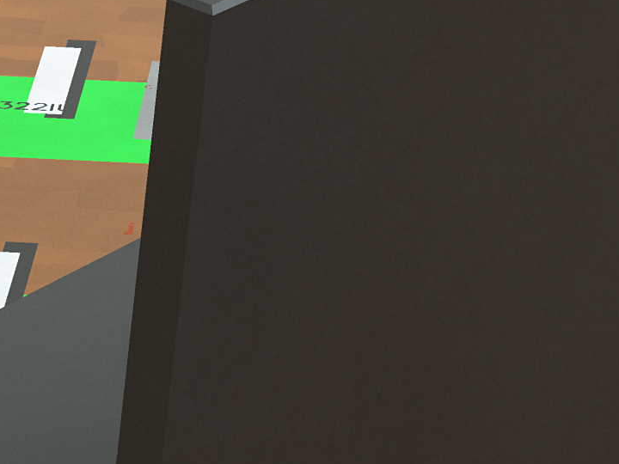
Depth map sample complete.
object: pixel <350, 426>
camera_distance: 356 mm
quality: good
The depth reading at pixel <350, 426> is 356 mm.
